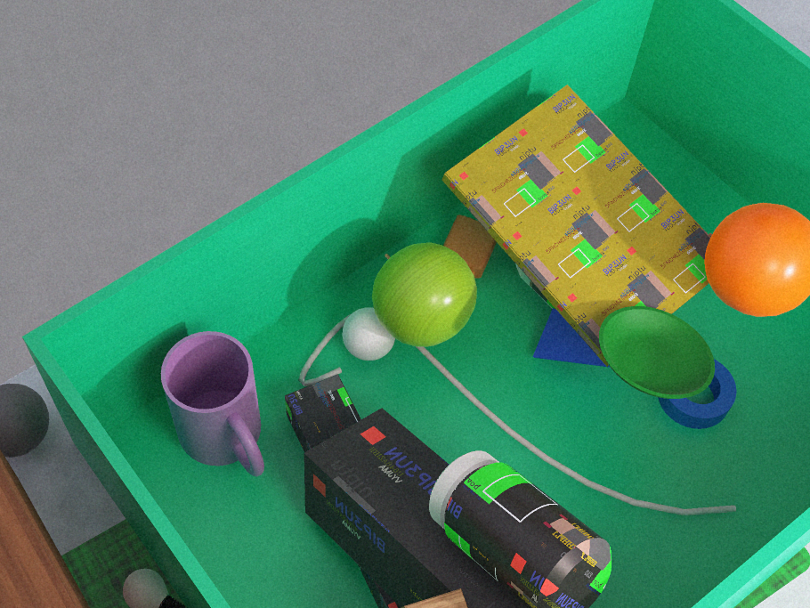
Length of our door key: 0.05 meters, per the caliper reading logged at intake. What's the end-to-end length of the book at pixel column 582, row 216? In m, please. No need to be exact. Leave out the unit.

0.18

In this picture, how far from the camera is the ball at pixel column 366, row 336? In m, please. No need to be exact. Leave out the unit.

0.9

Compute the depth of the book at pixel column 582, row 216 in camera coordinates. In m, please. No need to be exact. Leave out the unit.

0.86

